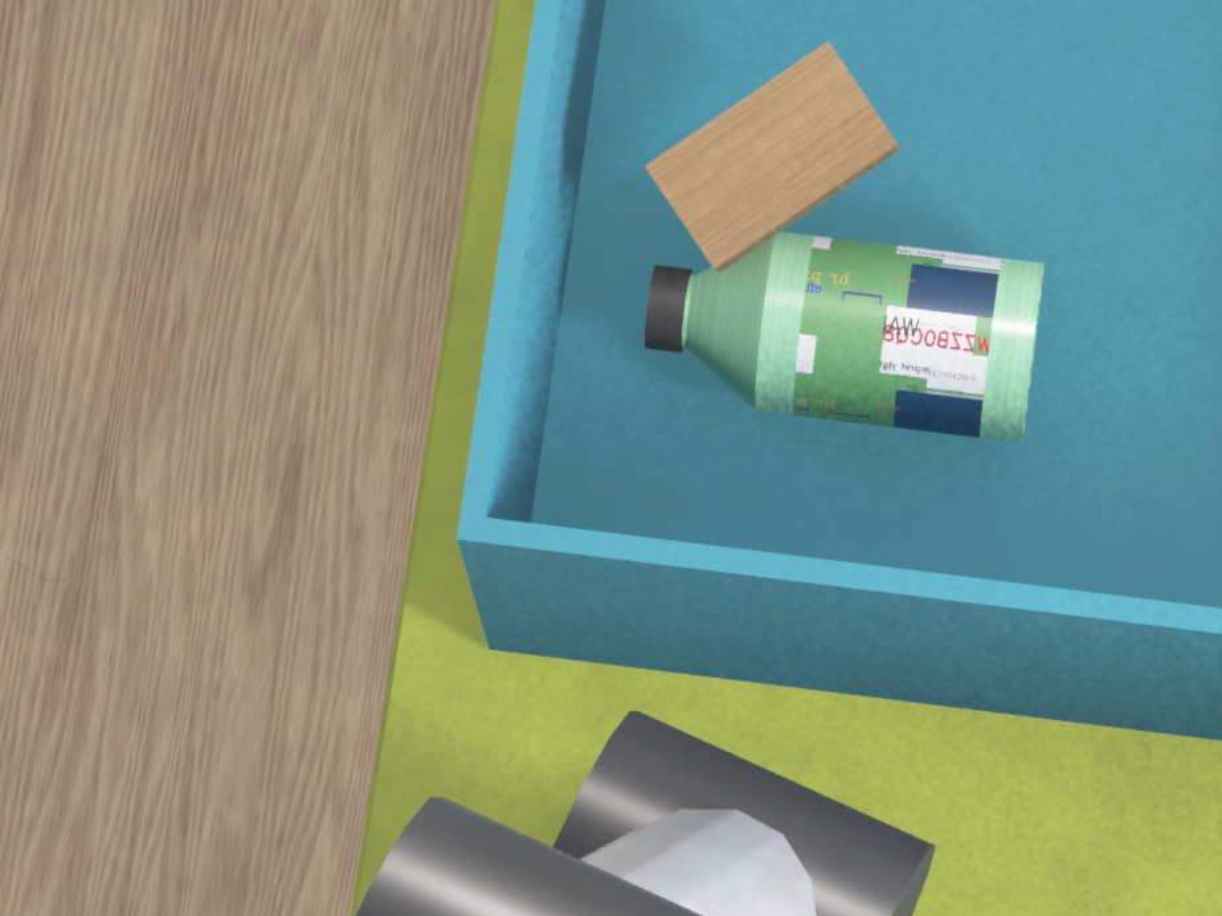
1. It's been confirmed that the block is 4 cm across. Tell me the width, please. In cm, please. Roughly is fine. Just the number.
4
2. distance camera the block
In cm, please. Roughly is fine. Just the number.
196
